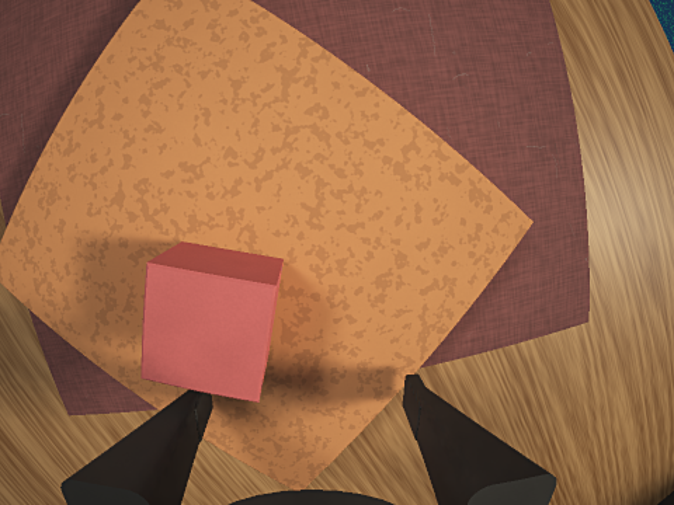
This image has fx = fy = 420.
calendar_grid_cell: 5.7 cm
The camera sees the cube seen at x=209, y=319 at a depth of 12.6 cm.
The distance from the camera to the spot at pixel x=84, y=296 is 16.3 cm.
